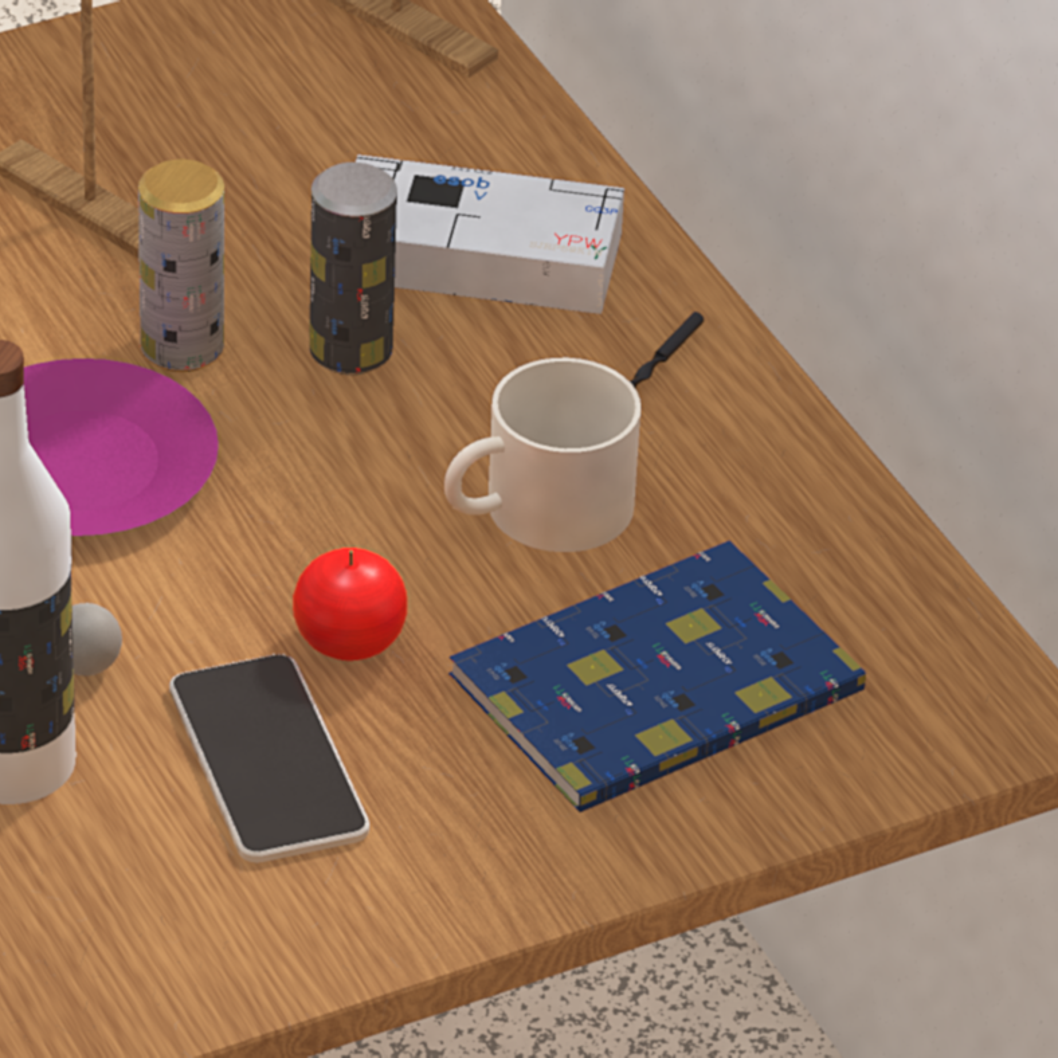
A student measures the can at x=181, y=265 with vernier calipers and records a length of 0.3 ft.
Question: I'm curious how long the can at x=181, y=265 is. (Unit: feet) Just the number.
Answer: 0.3

